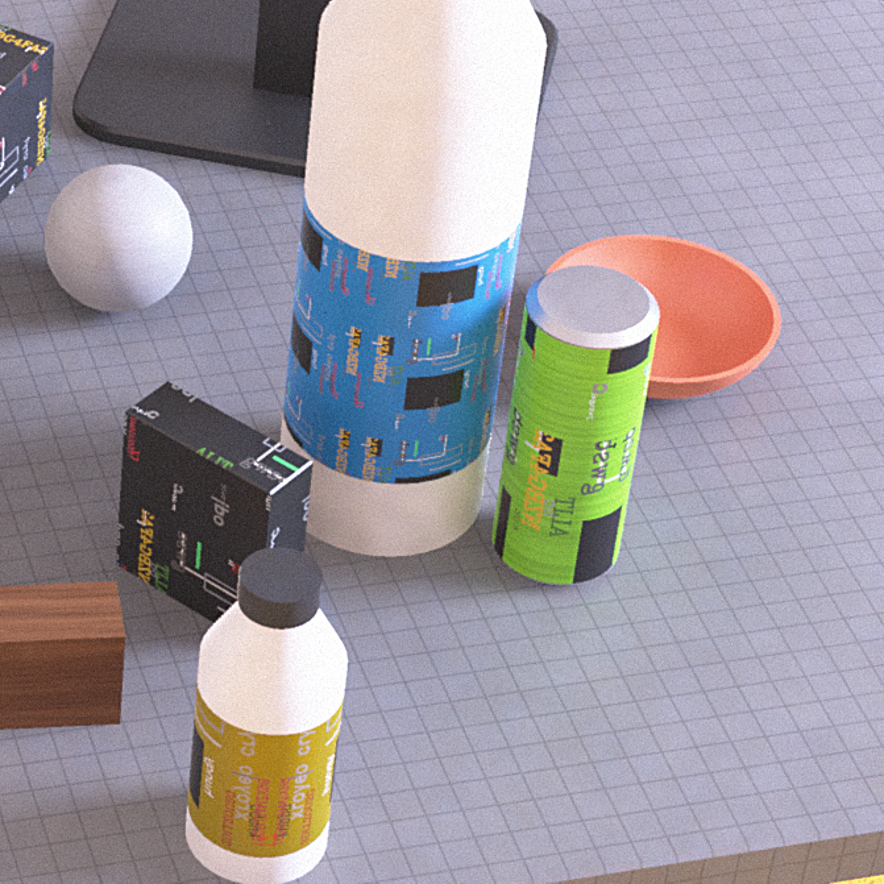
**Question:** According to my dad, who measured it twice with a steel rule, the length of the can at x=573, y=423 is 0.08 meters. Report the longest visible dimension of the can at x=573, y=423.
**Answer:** 0.08 meters

